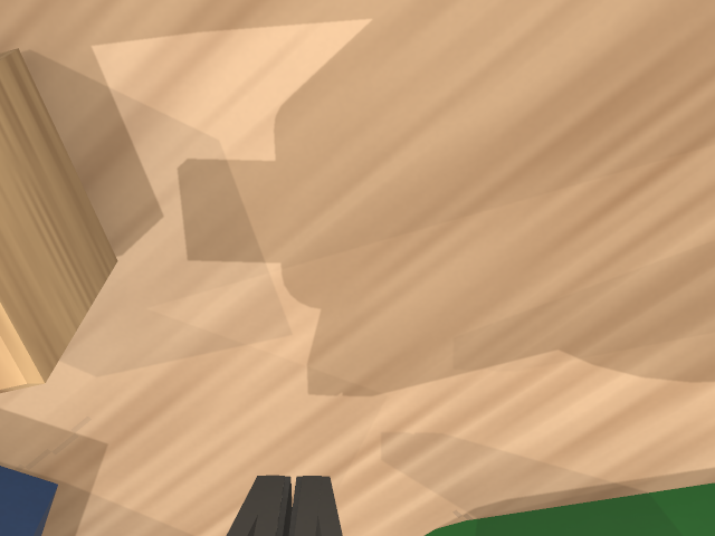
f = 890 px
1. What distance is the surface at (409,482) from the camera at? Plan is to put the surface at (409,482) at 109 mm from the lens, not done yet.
131 mm
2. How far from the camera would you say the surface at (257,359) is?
121 mm
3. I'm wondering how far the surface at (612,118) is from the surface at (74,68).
62 mm
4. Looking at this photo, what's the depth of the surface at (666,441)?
125 mm
